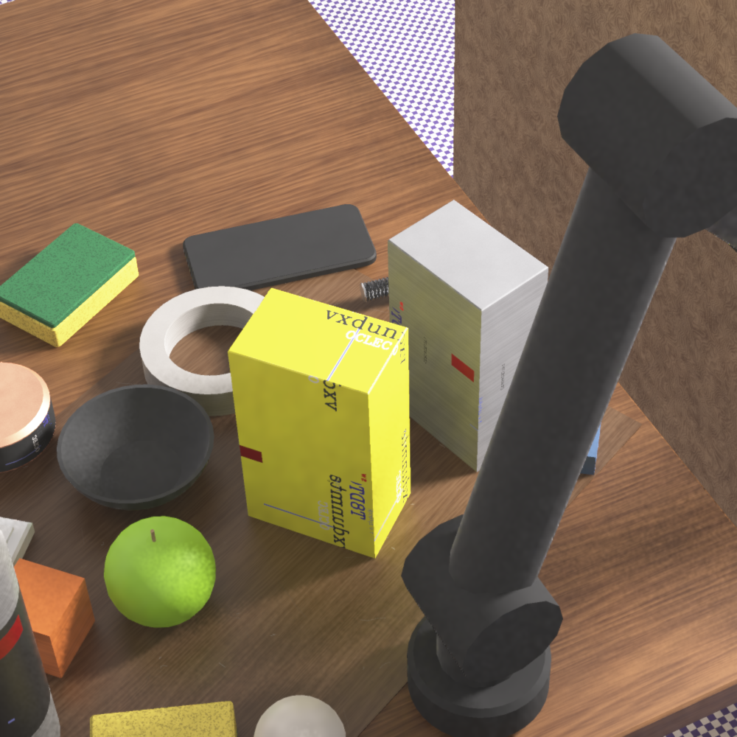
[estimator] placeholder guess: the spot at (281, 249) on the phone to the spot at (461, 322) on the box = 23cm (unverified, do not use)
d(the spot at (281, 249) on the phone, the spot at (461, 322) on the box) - 29cm
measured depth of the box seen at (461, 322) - 114cm
